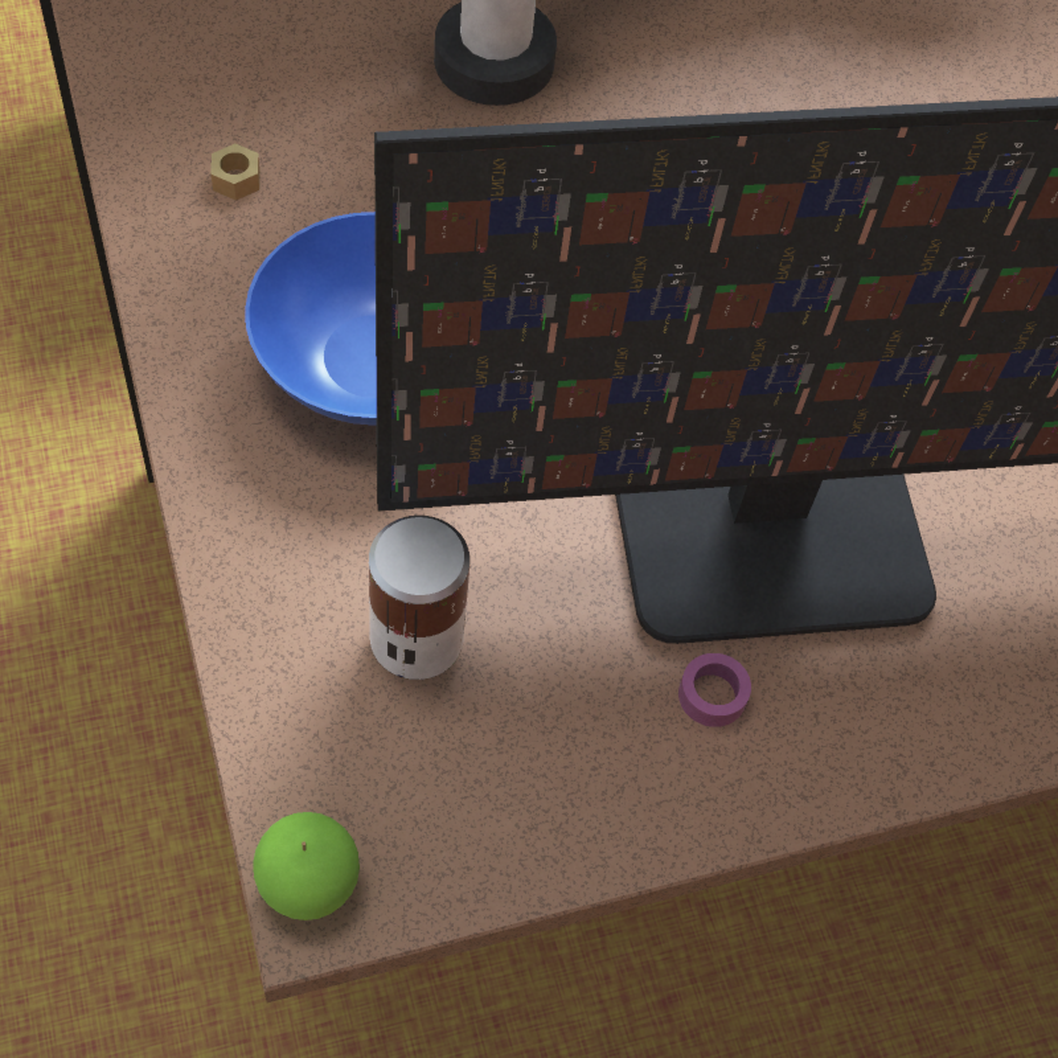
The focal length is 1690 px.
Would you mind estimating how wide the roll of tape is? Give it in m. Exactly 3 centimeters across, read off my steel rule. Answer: 0.03 m
